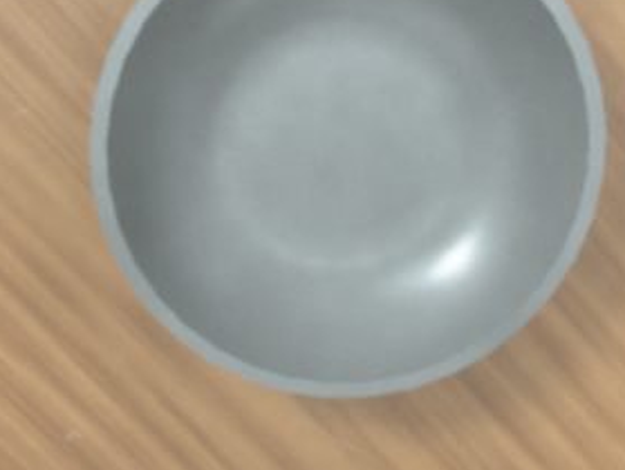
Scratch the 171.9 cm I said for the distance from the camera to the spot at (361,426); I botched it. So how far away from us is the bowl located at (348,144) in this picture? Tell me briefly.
18.3 cm from the camera.
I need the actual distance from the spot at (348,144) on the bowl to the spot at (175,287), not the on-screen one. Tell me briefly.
~4.4 cm
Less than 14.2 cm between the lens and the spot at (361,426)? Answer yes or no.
no
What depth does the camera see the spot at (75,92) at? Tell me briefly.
I'd estimate 18.1 cm.
